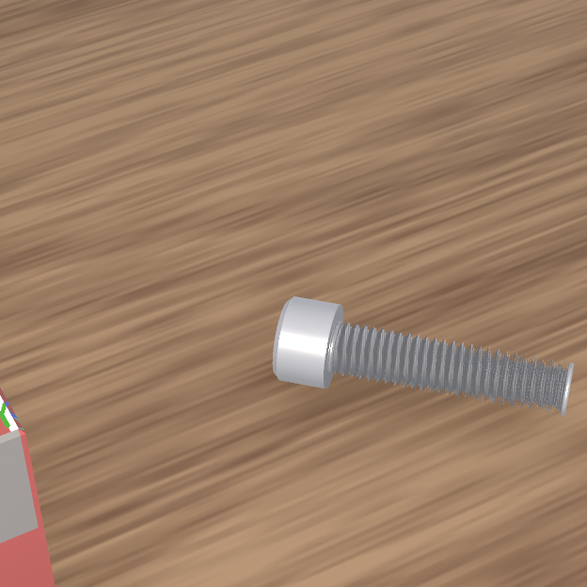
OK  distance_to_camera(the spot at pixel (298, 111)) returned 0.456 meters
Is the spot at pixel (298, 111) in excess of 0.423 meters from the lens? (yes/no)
Yes
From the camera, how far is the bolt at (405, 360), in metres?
The camera is 0.363 meters from the bolt at (405, 360).
